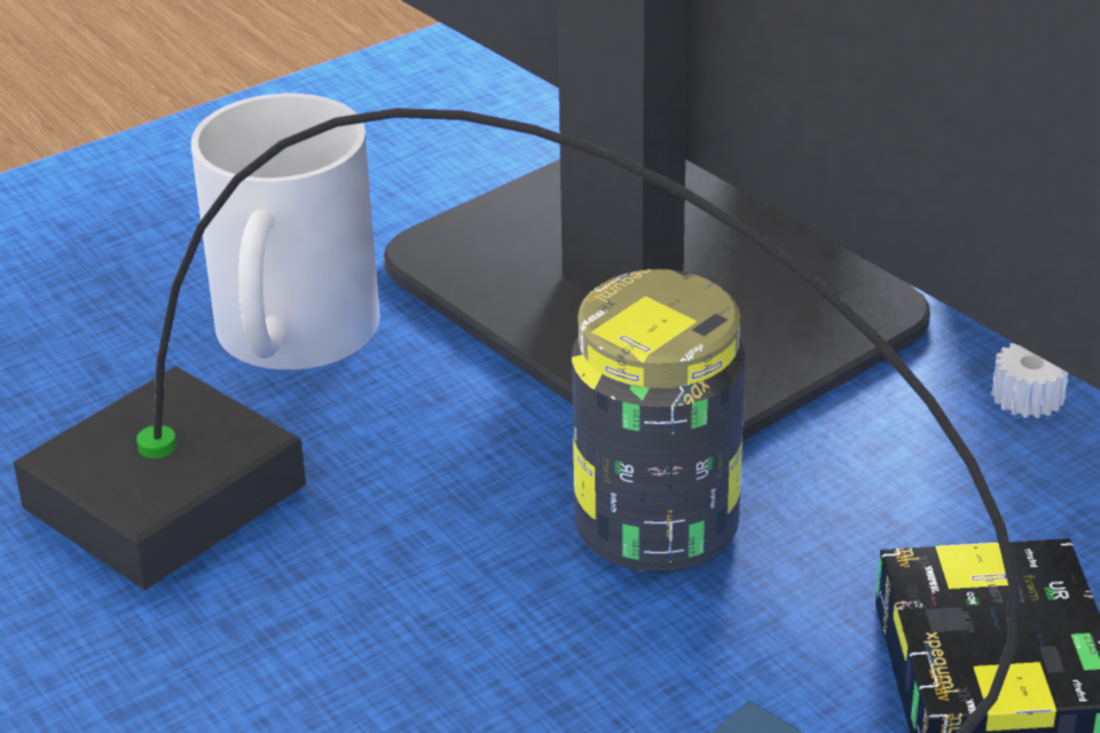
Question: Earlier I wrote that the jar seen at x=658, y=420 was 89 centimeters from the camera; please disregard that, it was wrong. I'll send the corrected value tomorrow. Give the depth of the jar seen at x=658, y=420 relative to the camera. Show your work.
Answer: Physical size: about 6.5 cm
Edges: (573, 420), (743, 420)
Size in pixels = 743 - 573 = 170 px
Focal length: about 2250 px
Depth = focal length * physical size / size in pixels = 2250 * 6.5 / 170 = 86.0 cm
